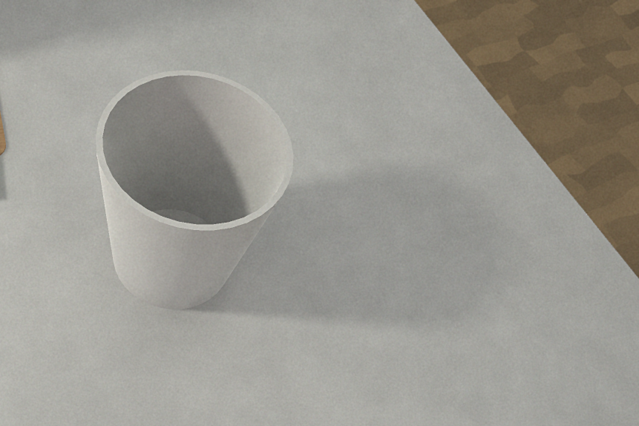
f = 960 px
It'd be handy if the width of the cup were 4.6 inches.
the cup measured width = 3.4 inches
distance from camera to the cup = 20 inches
